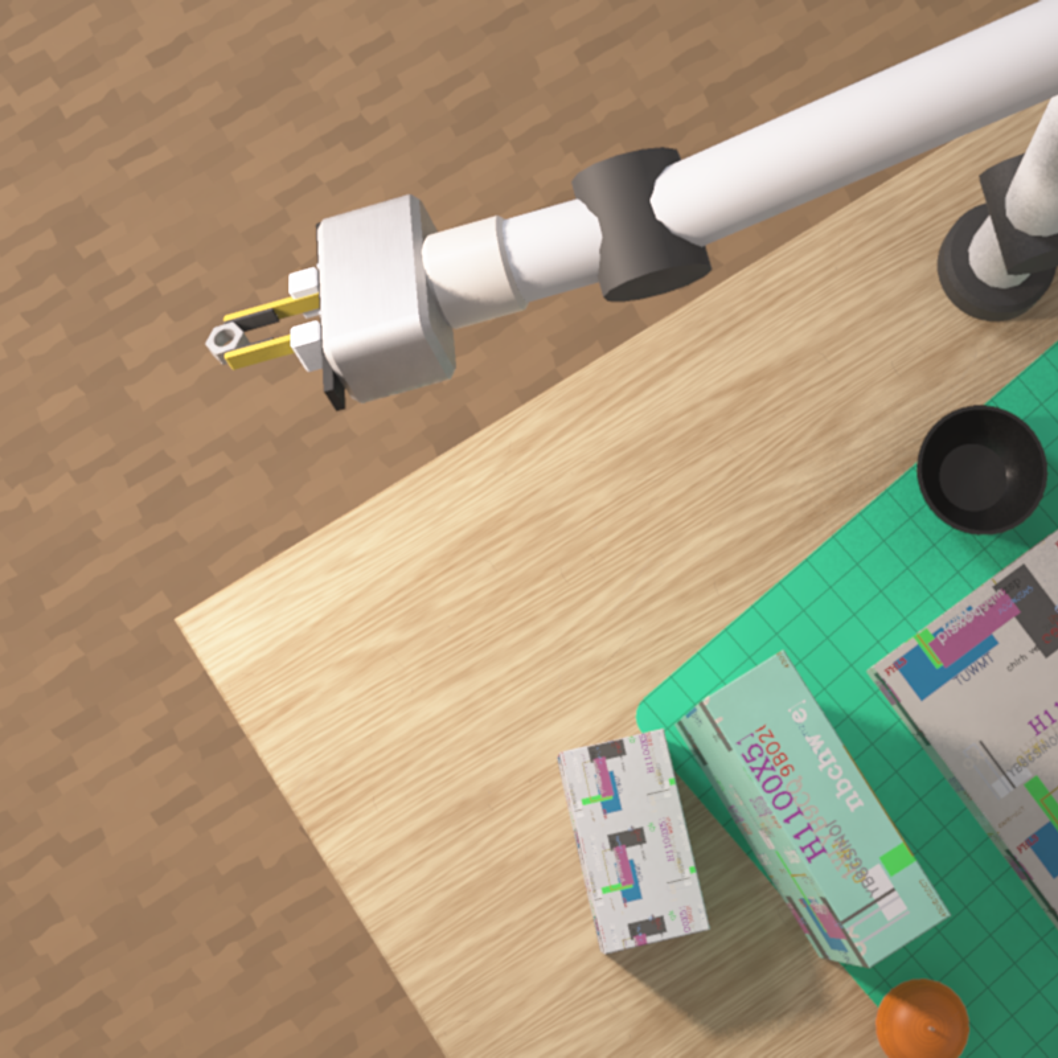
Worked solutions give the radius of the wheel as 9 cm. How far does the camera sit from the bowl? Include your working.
Physical size ~ 8.8 cm
Edges: (917, 470), (1046, 470)
Size in pixels = 1046 - 917 = 129 px
Focal length ~ 2470 px
Distance = focal length * physical size / size in pixels = 2470 * 8.8 / 129 = 168.5 cm
